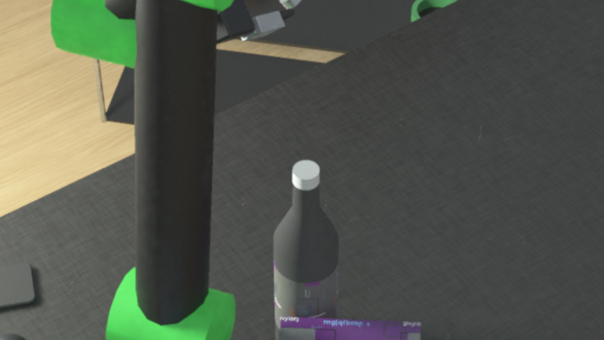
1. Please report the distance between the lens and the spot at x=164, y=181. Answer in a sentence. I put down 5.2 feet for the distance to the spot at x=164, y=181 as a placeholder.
The depth is 5.5 feet.
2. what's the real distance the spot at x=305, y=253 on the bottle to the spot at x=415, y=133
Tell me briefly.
~1.5 feet
